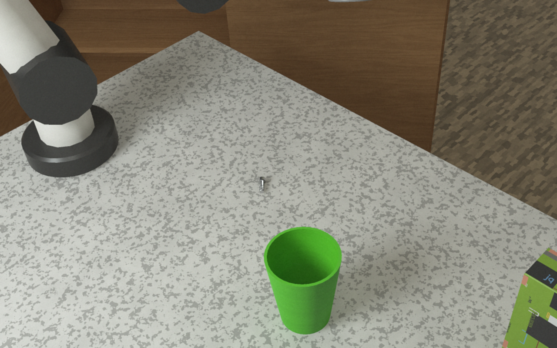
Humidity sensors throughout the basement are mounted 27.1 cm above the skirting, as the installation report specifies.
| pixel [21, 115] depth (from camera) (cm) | 147.3 |
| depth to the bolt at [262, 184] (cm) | 88.4 |
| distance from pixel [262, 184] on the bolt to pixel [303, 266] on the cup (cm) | 18.1 |
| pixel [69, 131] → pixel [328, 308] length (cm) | 43.4 |
